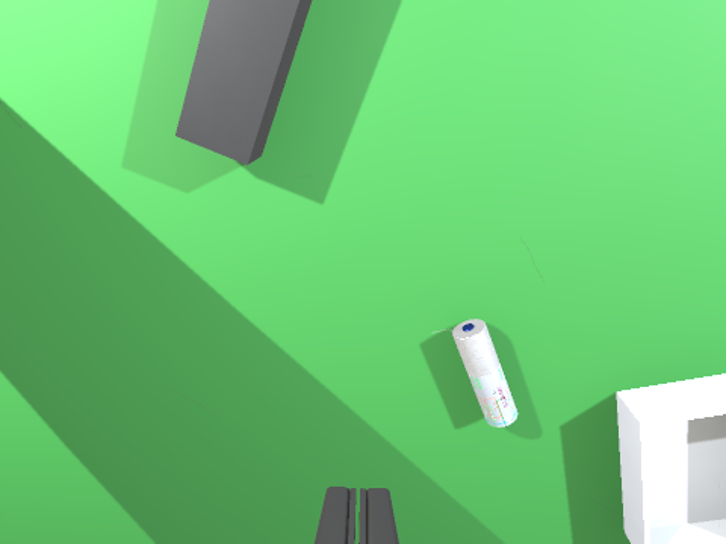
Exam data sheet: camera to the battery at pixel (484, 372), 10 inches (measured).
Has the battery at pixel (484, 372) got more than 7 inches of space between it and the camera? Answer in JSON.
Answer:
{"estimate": true}
